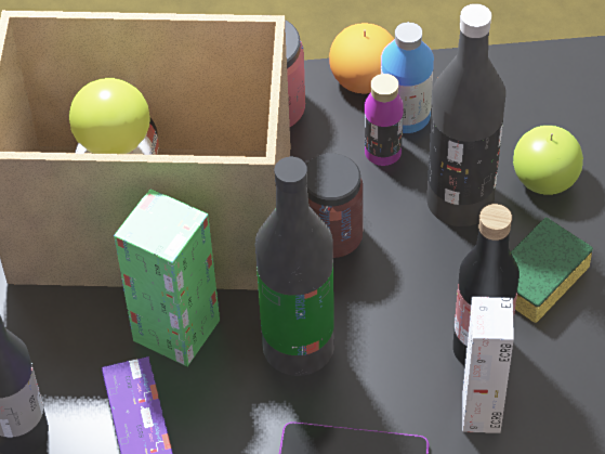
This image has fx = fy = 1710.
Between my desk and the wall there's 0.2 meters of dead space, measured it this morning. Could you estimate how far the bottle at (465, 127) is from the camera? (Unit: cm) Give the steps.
True span ≈ 7.3 cm
Opposite edges: (432, 112), (502, 117)
Apparent span = sqrt((502 - 432)^2 + (117 - 112)^2) = 70 px
Distance from the camera = focal length * true span / apparent span = 1710 * 7.3 / 70 = 178.3 cm
